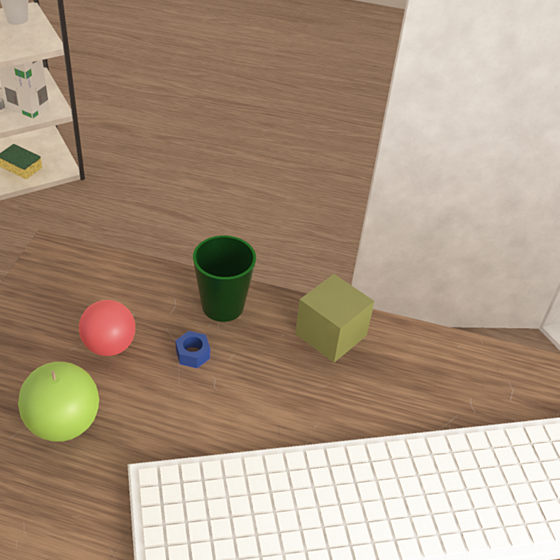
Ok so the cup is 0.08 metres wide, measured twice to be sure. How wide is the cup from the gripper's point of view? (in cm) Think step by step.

Actual size = 8.0 cm (given)
So the width is 8.0 cm.
